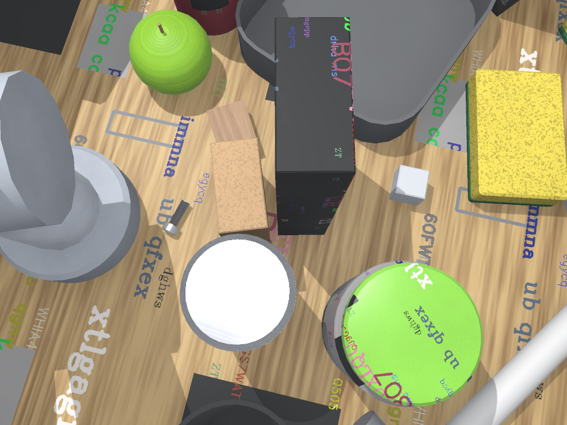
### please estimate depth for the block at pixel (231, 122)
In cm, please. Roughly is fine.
40 centimeters.

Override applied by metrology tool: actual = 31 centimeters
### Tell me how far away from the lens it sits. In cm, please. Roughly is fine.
31 centimeters.

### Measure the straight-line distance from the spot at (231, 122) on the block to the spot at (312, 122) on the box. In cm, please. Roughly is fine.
14 centimeters.

